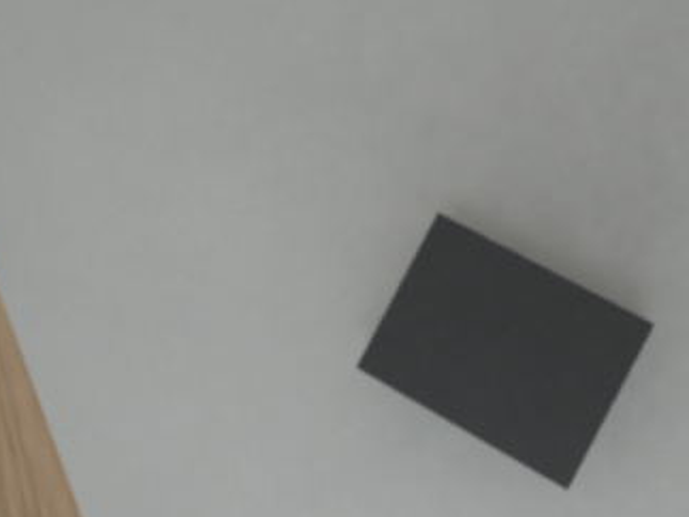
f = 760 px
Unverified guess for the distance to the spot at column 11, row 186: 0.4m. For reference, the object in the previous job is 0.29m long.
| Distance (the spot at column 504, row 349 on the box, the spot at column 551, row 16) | 0.118m |
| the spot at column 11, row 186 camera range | 0.315m |
